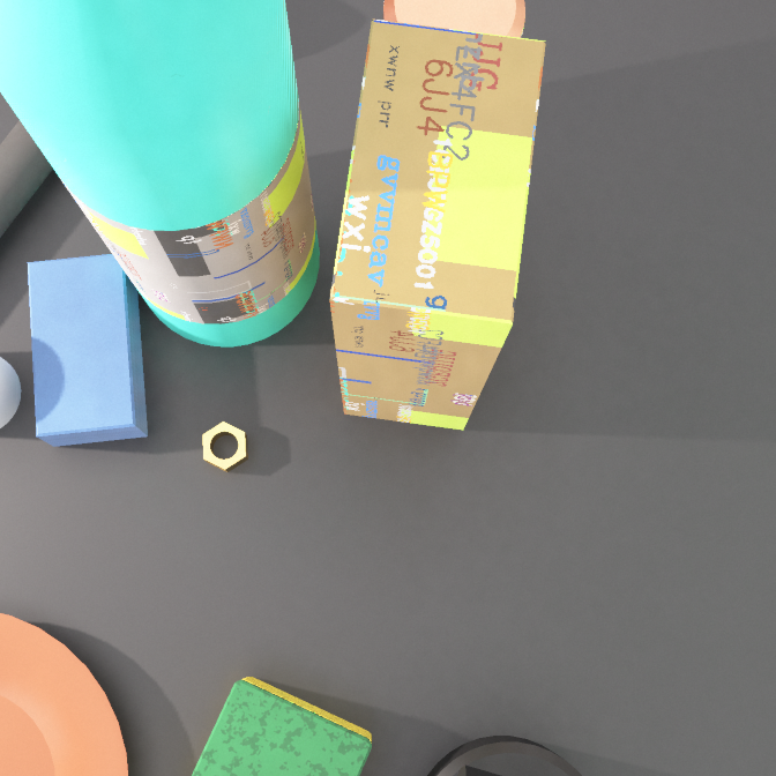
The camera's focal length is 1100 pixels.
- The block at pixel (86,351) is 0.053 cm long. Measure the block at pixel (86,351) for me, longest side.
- I think there's been a mix-up: it looks like 8.3 cm, not 0.053 cm.
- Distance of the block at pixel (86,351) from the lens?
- Its depth is about 48.9 cm.
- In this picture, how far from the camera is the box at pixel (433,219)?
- Somewhere near 33.8 cm.
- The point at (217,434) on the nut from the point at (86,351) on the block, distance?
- roughly 6.9 cm
